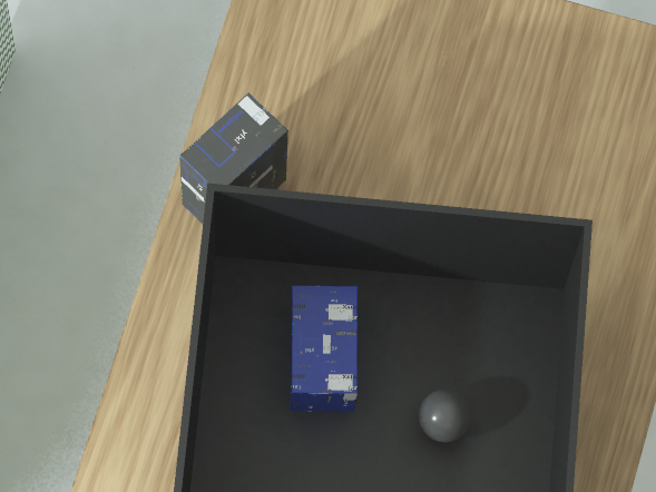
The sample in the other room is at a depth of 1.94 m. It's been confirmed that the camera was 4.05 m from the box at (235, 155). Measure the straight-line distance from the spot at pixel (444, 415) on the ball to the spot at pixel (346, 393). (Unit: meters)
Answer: 0.13 m.
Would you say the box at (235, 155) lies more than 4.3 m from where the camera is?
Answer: Nope.
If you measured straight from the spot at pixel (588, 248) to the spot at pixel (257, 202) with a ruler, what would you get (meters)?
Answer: 0.41 m.
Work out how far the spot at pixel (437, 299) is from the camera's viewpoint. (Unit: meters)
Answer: 4.19 m.
